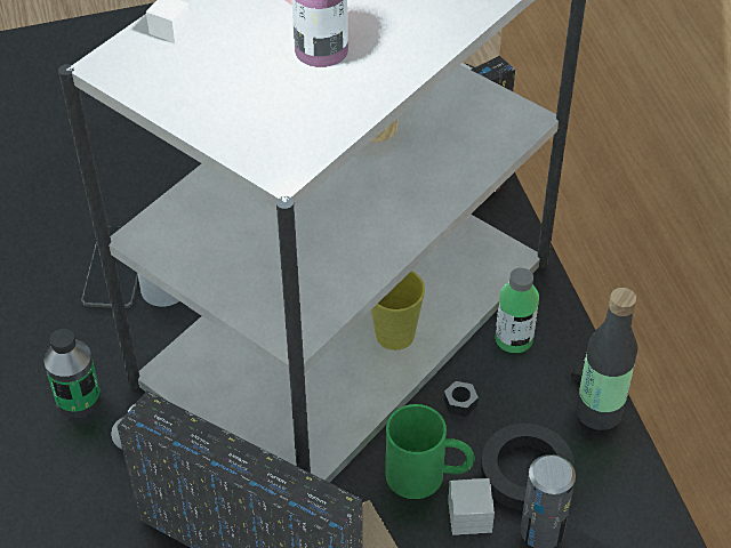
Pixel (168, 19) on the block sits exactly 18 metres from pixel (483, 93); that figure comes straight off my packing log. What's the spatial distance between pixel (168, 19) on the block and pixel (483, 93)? 18 metres can't be right. It looks like about 0.51 metres.
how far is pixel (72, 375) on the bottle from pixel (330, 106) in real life around 0.56 metres
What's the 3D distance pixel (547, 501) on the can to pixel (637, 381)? around 0.81 metres
